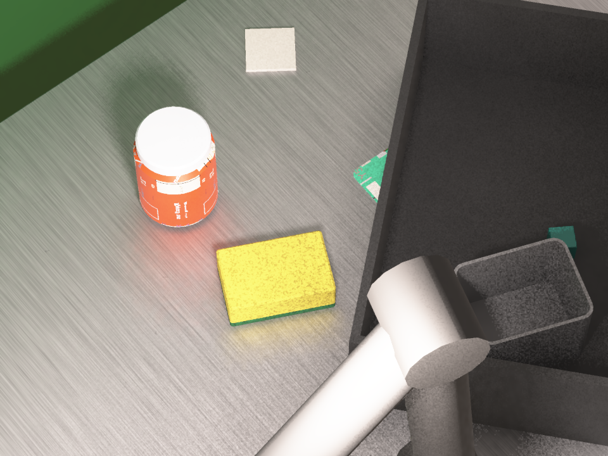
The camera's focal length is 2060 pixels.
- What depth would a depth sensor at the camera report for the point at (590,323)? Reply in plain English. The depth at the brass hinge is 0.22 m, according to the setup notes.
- It's roughly 1.97 m from the lens.
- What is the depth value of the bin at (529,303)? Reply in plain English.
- 1.98 m from the camera.
